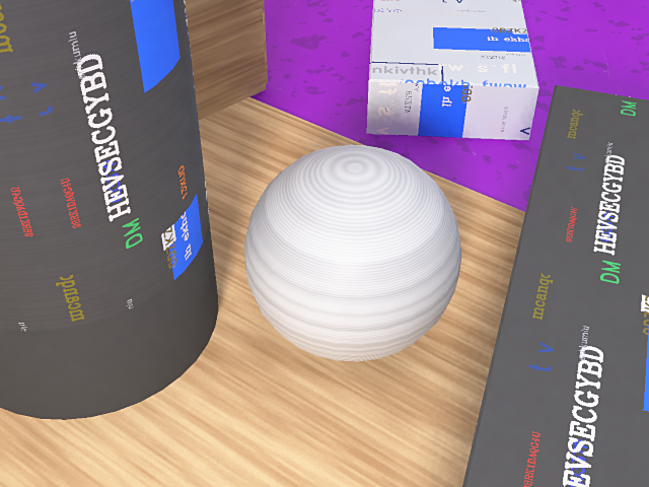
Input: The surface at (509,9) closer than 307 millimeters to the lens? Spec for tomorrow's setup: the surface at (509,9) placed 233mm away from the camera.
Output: no
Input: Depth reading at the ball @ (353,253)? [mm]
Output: 237 millimeters
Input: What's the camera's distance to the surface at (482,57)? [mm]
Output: 373 millimeters
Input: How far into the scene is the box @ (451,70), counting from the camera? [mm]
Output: 365 millimeters
